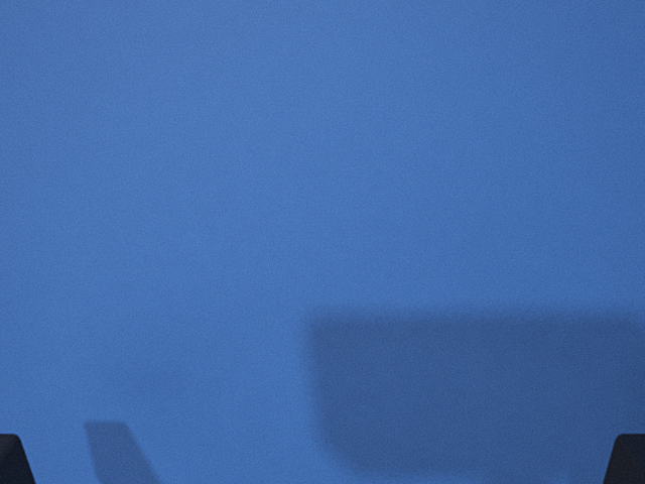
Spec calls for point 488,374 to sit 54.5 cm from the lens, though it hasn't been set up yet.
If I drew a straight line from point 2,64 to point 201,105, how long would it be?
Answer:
3.1 cm
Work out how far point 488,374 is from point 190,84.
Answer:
7.5 cm
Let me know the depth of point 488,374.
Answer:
10.5 cm
